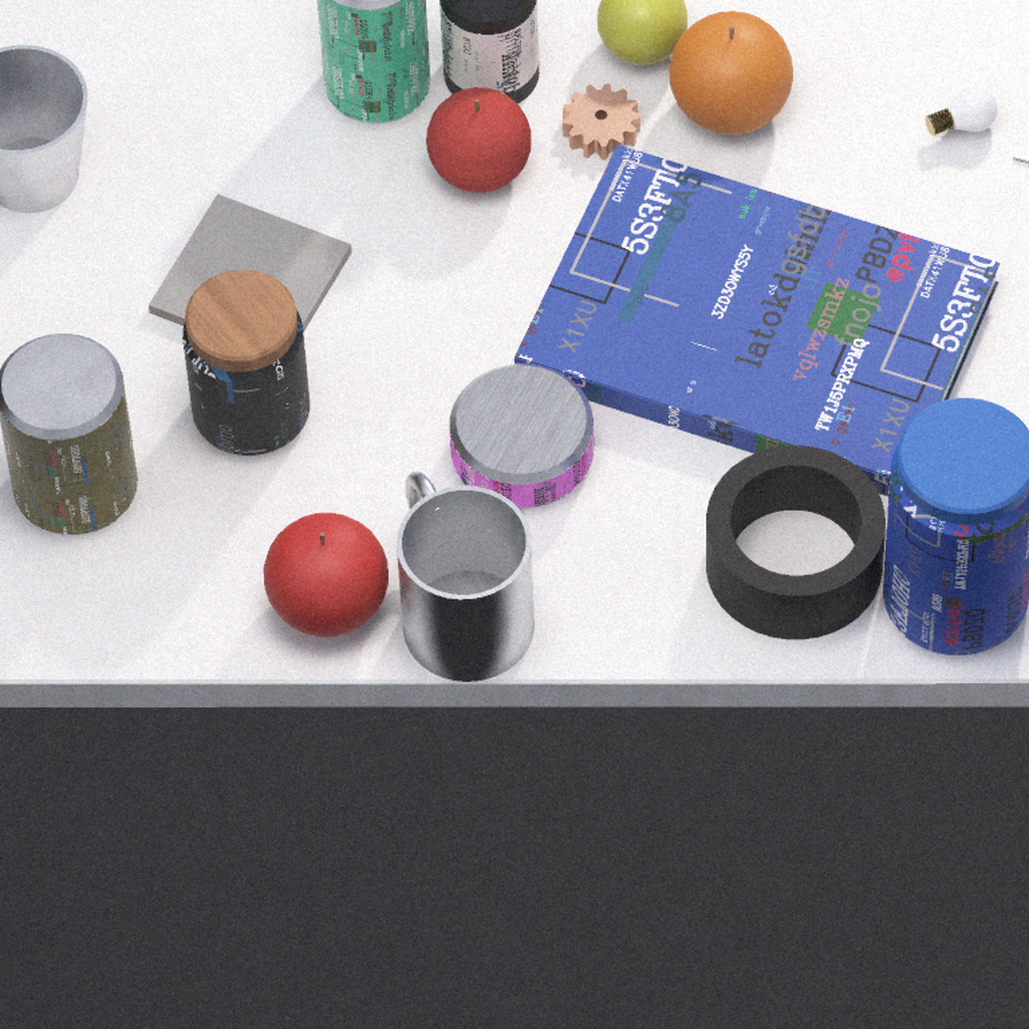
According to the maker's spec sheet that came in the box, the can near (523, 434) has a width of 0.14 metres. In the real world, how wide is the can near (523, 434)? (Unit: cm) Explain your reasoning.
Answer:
Actual span = 14.0 cm (given)
So the width is 14.0 cm.
